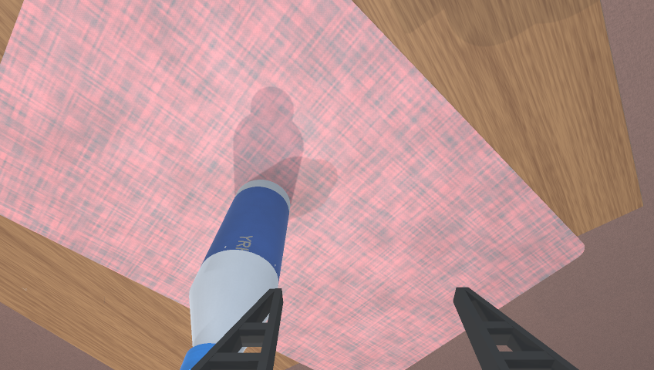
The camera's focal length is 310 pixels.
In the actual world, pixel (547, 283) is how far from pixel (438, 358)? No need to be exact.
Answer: about 26 inches
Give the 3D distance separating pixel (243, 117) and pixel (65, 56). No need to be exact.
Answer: about 6 inches
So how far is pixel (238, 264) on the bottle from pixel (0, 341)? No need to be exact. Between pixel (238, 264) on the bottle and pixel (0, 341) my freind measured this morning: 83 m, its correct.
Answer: That 83 m doesn't fit this picture. I'd estimate 83 inches.
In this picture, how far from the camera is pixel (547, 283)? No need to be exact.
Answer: about 55 inches
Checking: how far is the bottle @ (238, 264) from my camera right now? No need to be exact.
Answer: about 8 inches
